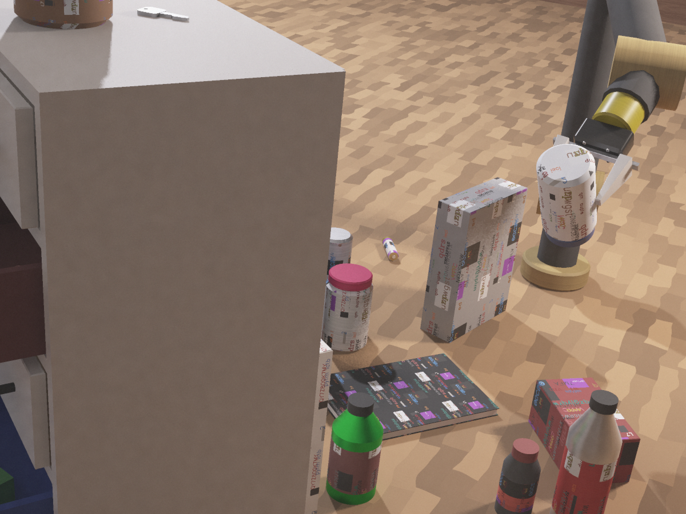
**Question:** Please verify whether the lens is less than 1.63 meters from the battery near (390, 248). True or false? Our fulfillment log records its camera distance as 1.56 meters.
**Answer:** true

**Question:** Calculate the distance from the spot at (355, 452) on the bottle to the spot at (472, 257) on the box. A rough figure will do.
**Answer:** 0.4 meters

